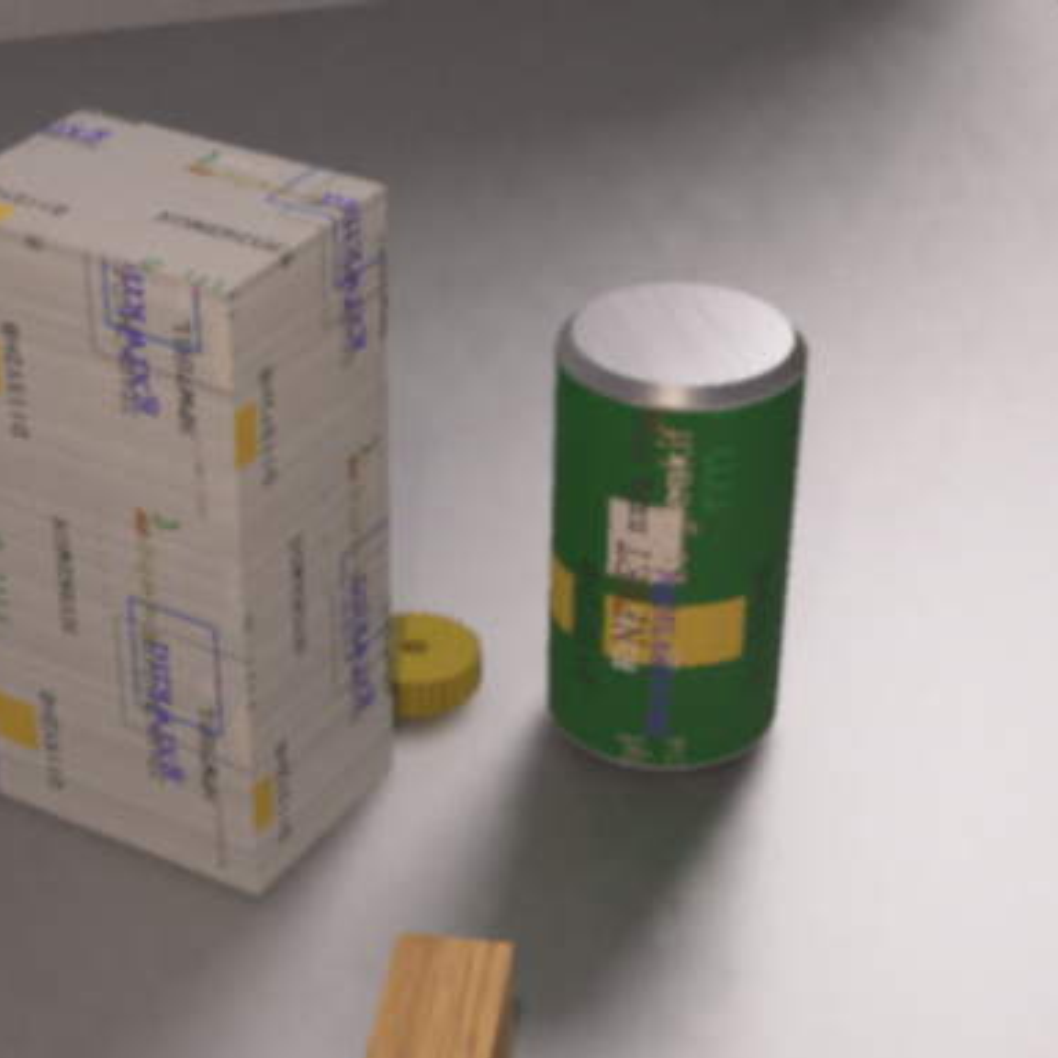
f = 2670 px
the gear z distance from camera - 30 inches
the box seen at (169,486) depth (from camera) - 25 inches
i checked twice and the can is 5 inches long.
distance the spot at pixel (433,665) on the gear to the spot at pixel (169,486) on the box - 6 inches
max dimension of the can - 5 inches
